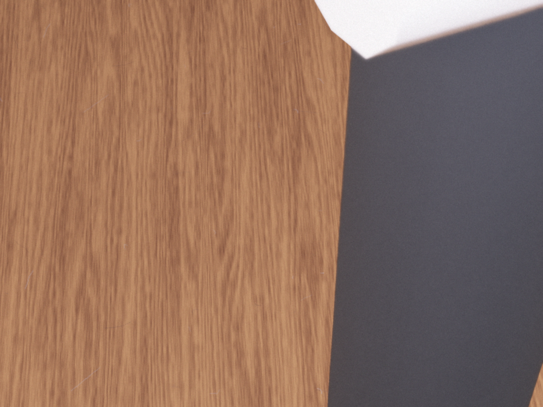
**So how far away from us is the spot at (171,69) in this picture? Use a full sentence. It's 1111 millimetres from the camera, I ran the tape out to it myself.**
The camera sees the spot at (171,69) at a depth of 1111 millimetres.

